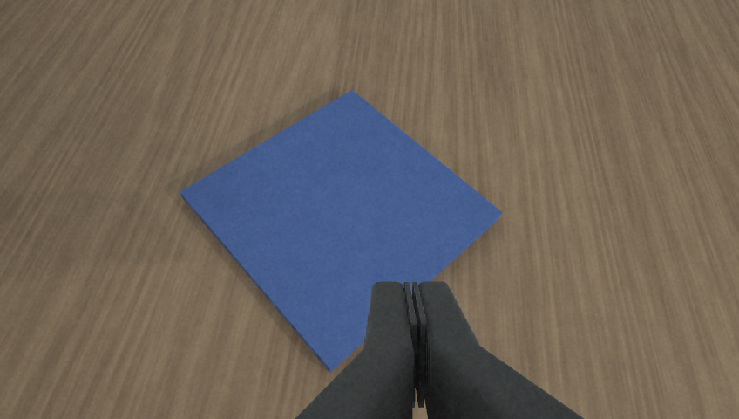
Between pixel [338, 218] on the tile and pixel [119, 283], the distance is 9.1 centimetres.
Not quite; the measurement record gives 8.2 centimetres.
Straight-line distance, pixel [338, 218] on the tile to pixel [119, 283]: 8.2 centimetres.
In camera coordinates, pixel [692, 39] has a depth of 26.5 centimetres.
